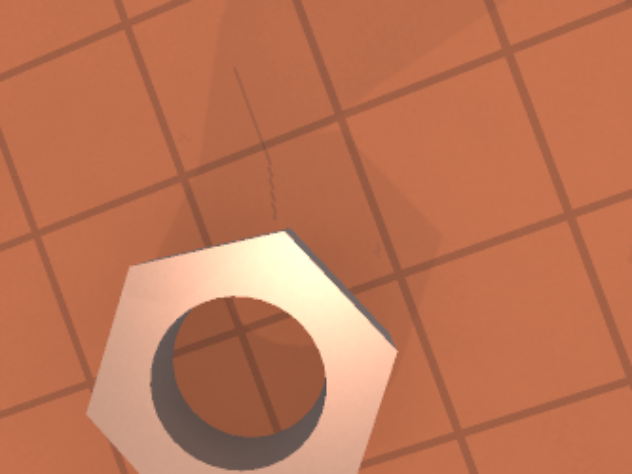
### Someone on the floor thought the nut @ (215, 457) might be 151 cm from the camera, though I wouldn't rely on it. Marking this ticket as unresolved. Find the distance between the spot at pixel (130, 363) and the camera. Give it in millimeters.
137 mm from the camera.

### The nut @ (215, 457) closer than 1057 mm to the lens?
Yes

